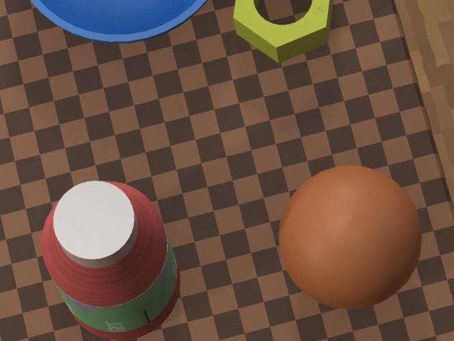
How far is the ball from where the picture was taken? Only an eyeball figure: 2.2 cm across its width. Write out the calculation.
Real size ~ 5.6 cm
Edge pixels: (299, 187), (400, 287)
Size in pixels = sqrt((400 - 299)**2 + (287 - 187)**2) = 142 px
Focal length ~ 2600 px
Depth = focal length * real size / size in pixels = 2600 * 5.6 / 142 = 102.5 cm
